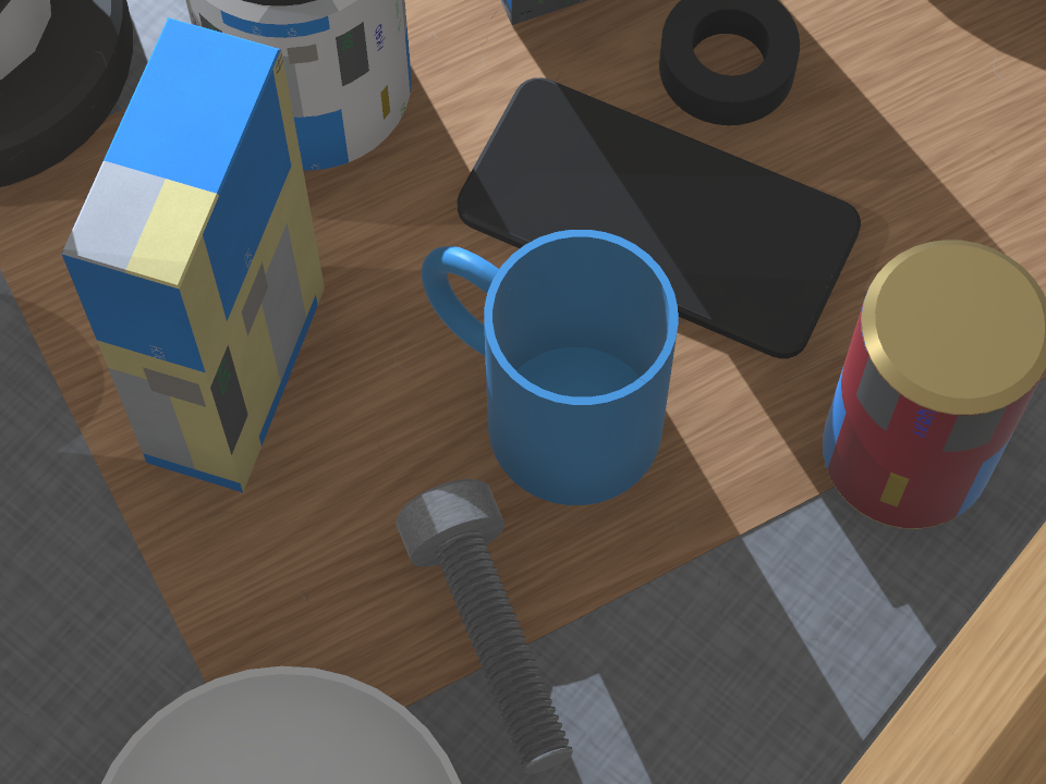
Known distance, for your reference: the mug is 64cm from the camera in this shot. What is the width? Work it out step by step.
Distance from the camera ≈ 64.0 cm (from the question)
Edges: (487, 388), (677, 308)
Size in the image = √((677 - 487)² + (388 - 308)²) = 206 px
Focal length ≈ 2310 px
Real size = distance from the camera × size in the image / focal length = 64.0 × 206 / 2310 = 5.7 cm
